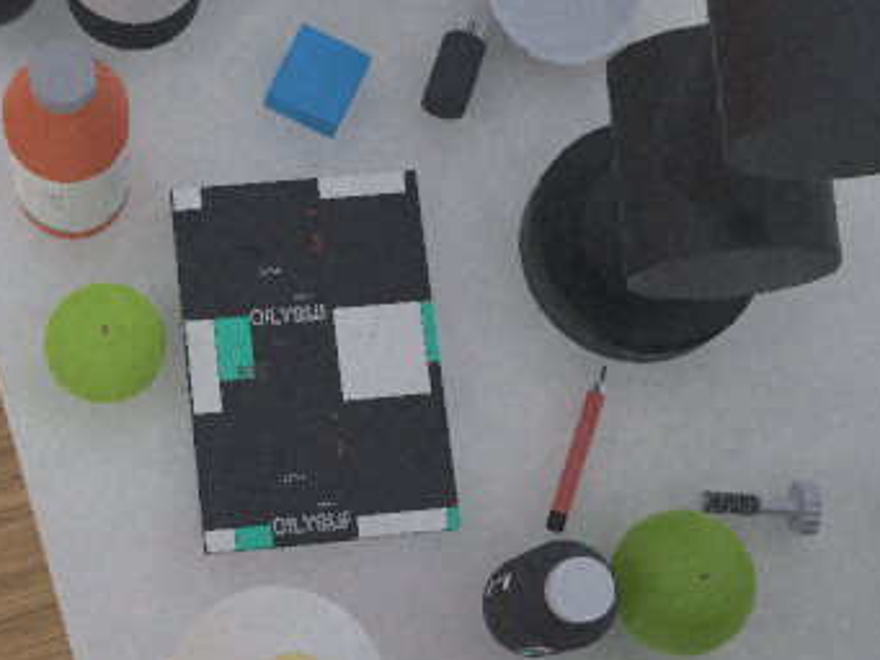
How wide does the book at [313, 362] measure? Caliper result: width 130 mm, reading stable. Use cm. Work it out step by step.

Physical span = 13.0 cm (as stated)
Answer: 13.0 cm
